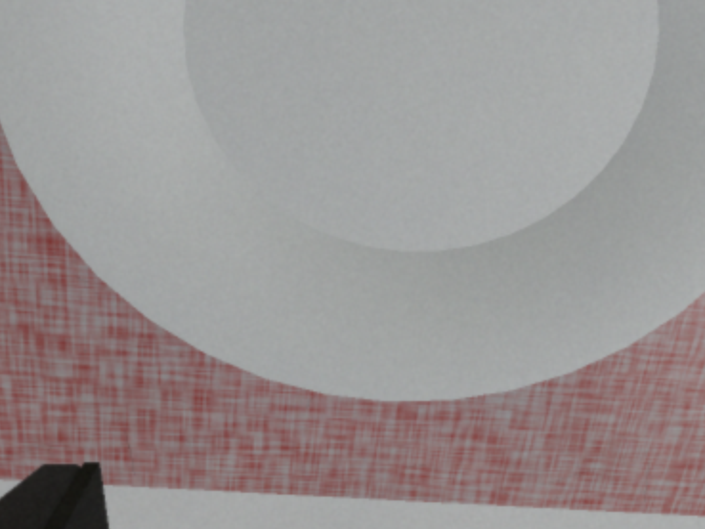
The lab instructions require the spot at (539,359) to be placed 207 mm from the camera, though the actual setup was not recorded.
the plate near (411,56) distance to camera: 276 mm.
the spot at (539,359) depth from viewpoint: 314 mm.
